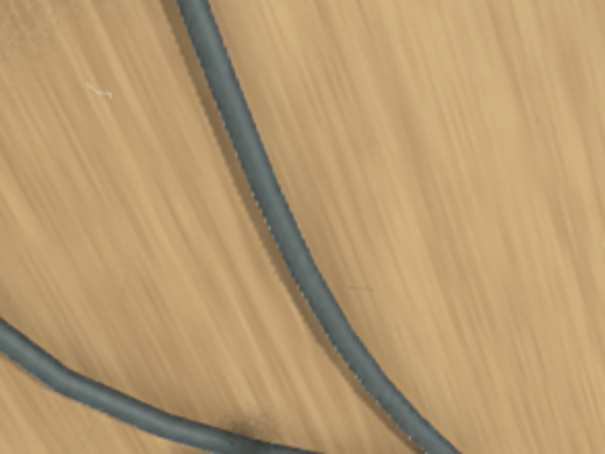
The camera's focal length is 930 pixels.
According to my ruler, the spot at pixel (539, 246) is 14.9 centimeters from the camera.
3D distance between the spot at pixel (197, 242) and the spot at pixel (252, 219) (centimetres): 0.9
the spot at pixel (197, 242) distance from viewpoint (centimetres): 14.5
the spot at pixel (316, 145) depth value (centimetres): 13.9
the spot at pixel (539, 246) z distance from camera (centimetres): 14.9
